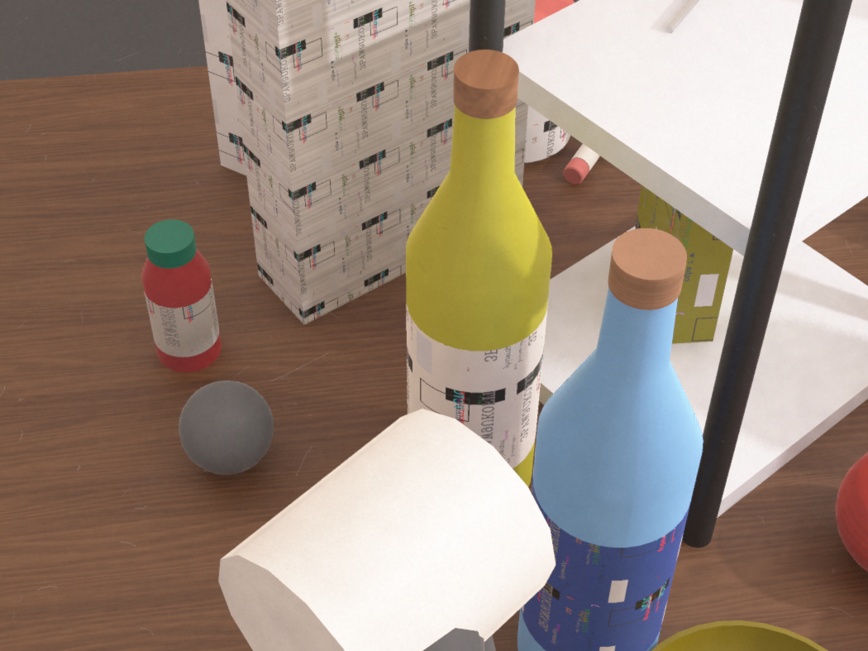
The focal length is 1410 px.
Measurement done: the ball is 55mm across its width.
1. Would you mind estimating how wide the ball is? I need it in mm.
55mm
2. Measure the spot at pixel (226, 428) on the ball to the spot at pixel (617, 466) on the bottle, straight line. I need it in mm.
288mm
